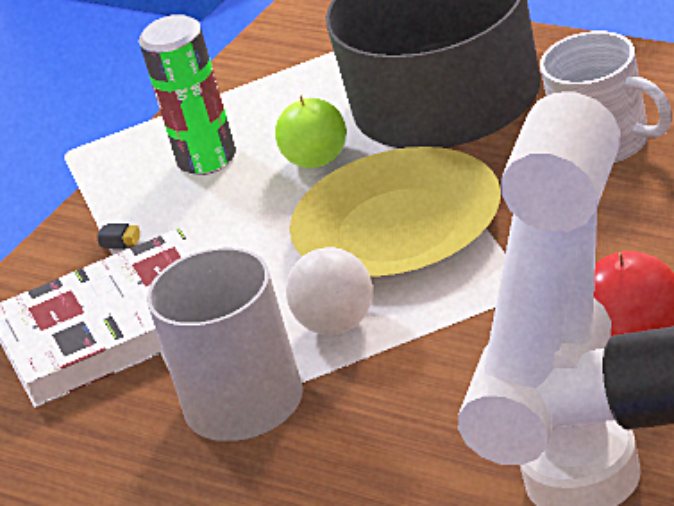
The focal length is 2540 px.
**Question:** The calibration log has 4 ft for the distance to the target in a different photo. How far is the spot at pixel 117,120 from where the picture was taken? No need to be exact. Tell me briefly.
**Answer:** 12 ft.

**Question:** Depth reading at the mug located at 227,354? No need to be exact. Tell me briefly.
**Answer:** About 6 ft.

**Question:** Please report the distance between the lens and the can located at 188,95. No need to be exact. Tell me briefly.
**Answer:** Maybe 7 ft.

